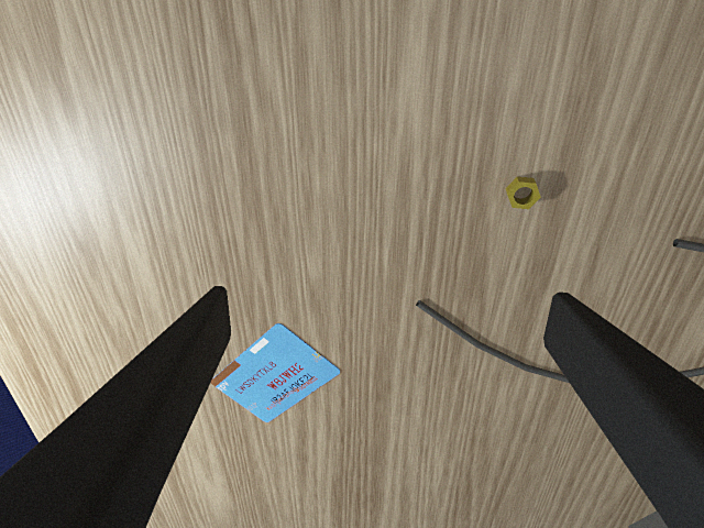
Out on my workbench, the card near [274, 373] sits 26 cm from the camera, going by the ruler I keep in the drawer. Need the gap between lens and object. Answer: 26 cm
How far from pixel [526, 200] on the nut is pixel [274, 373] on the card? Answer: 16.2 cm
